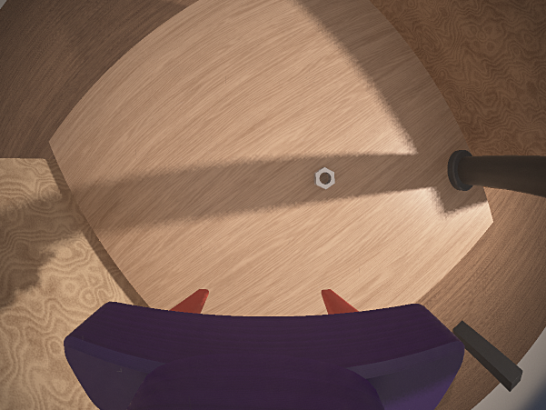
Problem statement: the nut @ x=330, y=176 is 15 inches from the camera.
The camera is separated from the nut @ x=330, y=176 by 15 inches.
